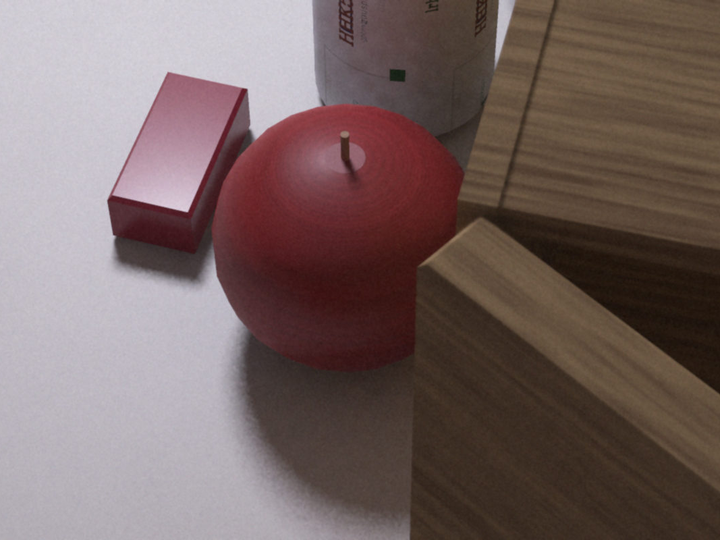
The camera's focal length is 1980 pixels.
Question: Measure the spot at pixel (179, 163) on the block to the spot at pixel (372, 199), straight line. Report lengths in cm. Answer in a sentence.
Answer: The spot at pixel (179, 163) on the block and the spot at pixel (372, 199) are 10 cm apart.

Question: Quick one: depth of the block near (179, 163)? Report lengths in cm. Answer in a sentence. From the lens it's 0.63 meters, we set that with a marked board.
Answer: The range from the camera to the block near (179, 163) is 63 cm.

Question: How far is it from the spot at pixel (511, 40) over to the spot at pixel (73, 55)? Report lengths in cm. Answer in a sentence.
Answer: The spot at pixel (511, 40) and the spot at pixel (73, 55) are 39.5 cm apart.

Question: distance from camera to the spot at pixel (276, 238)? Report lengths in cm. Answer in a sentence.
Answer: The camera is separated from the spot at pixel (276, 238) by 55.7 cm.

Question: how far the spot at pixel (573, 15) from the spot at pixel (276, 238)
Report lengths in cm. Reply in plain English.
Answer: Straight-line distance, the spot at pixel (573, 15) to the spot at pixel (276, 238): 24.8 cm.

